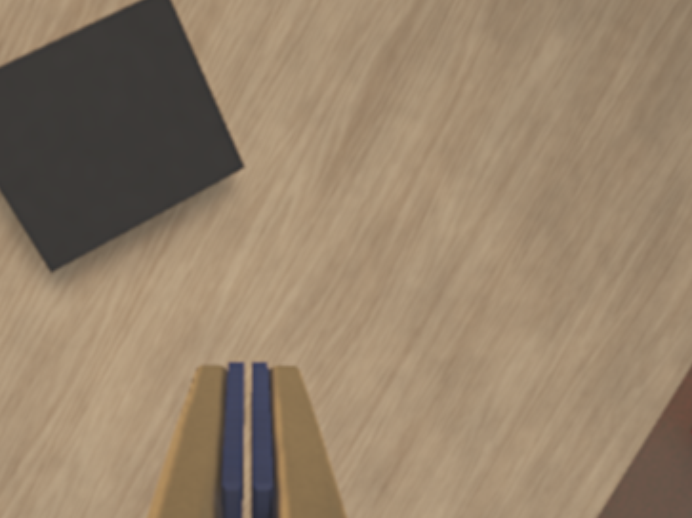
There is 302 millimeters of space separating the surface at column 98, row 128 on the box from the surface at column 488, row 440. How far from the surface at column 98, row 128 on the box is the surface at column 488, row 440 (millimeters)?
302 mm
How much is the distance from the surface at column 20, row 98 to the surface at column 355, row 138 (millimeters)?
around 153 mm
